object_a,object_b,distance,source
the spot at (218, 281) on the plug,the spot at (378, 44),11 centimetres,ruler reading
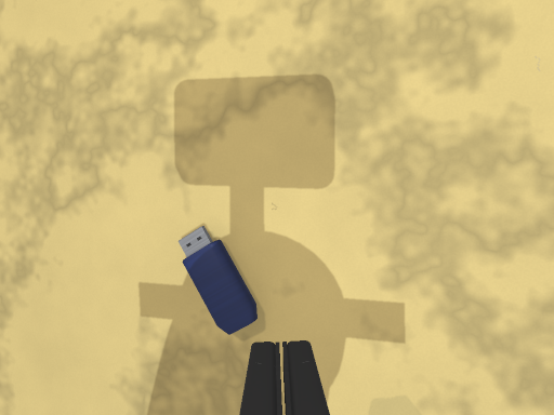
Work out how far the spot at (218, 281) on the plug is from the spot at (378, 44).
11 centimetres.

